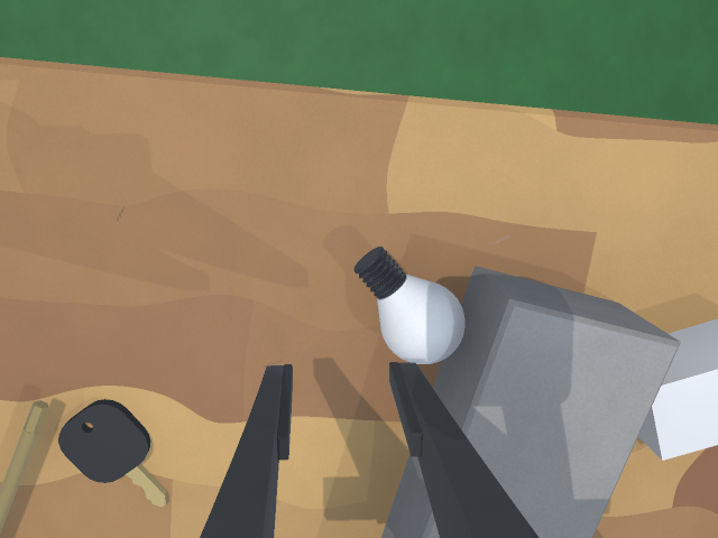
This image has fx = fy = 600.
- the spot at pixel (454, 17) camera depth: 1017 mm
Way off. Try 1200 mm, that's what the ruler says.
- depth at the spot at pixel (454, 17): 1200 mm
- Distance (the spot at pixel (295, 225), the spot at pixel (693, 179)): 151 mm
